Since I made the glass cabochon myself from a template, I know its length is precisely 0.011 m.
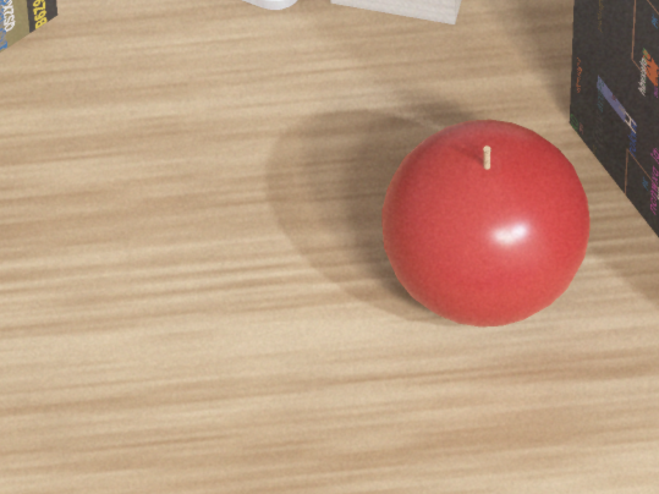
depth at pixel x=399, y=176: 1.83 m
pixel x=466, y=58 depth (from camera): 1.93 m
